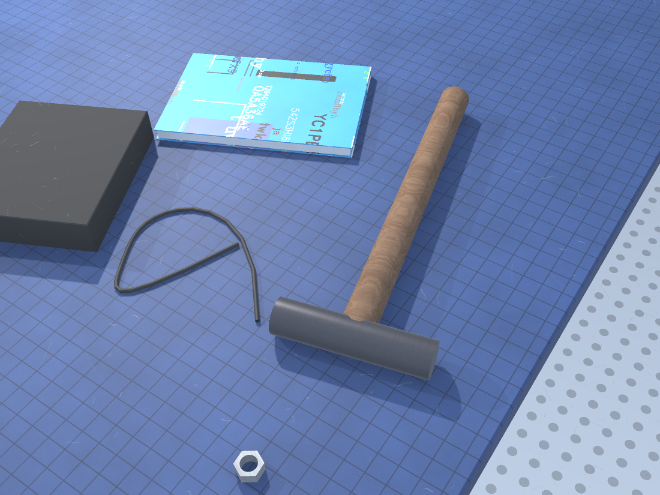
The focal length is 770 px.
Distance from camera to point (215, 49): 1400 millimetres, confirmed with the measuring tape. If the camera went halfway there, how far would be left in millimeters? 700 millimetres
